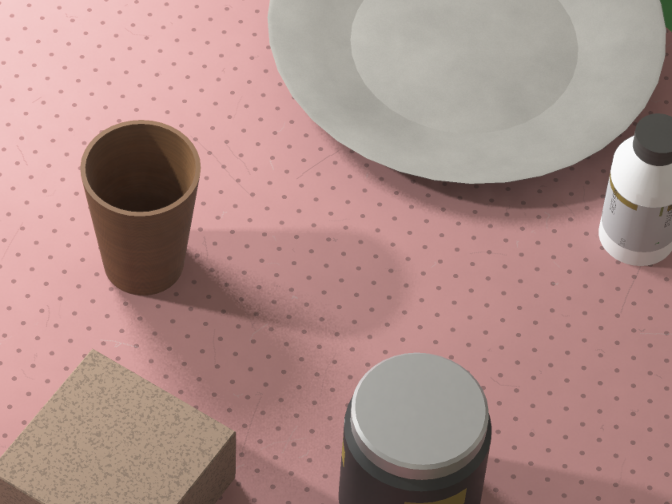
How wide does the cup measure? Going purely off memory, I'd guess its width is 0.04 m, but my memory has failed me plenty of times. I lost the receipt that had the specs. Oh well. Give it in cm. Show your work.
Depth ~ 158.8 cm
Opposite edges: (91, 219), (196, 193)
Apparent span = sqrt((196 - 91)**2 + (219 - 193)**2) = 108 px
Focal length ~ 2680 px
Real span = depth * apparent span / focal length = 158.8 * 108 / 2680 = 6.4 cm
